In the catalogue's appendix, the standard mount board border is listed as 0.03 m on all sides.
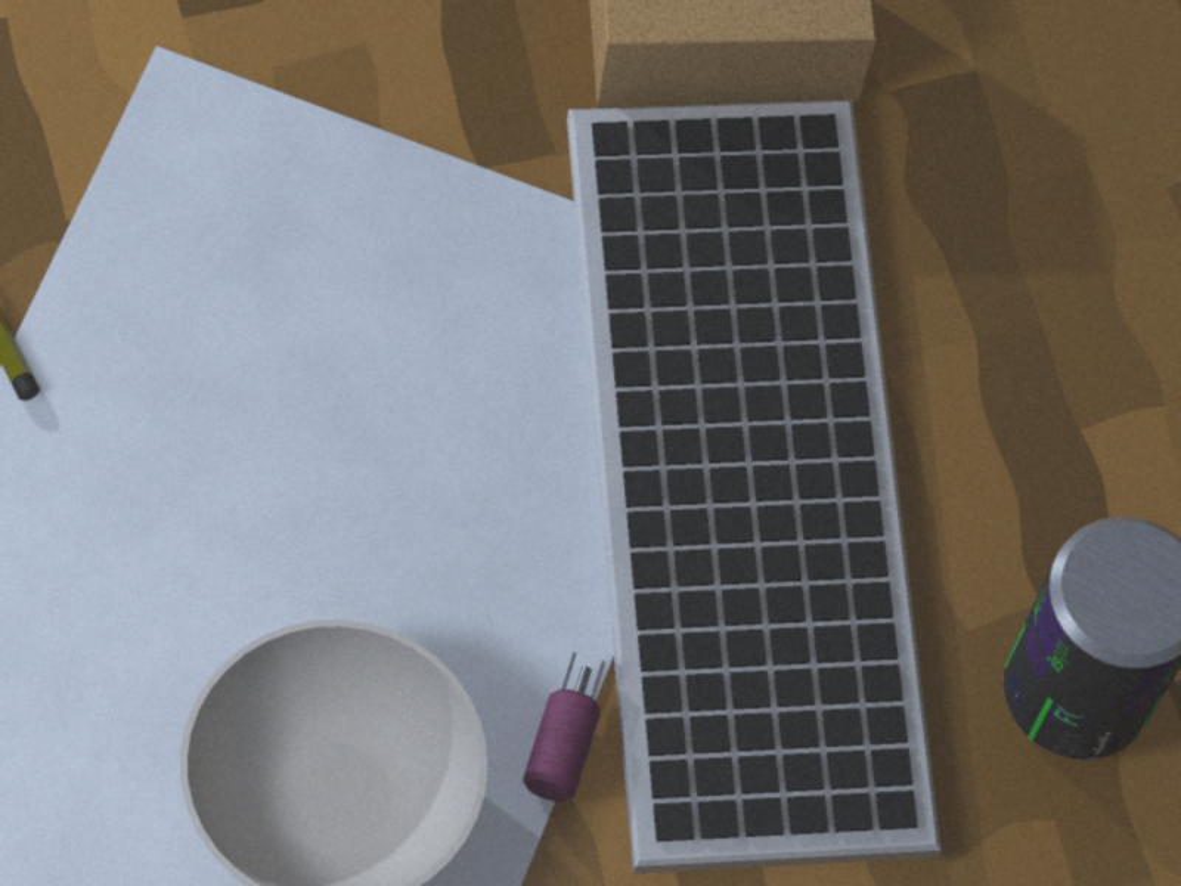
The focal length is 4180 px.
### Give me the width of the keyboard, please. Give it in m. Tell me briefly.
Edge to edge, the keyboard spans 0.13 m.

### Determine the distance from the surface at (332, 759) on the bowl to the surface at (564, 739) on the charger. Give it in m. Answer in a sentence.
Between the surface at (332, 759) on the bowl and the surface at (564, 739) on the charger, the distance is 0.1 m.

